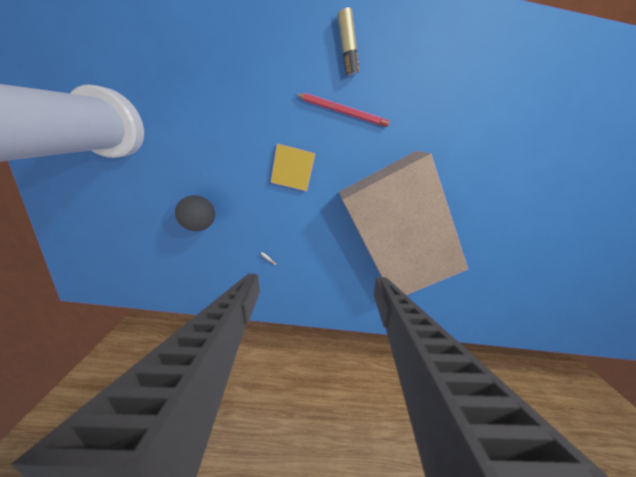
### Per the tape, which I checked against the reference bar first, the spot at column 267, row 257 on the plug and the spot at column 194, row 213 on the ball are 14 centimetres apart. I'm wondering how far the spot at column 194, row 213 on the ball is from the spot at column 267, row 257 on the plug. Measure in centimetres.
14 centimeters.

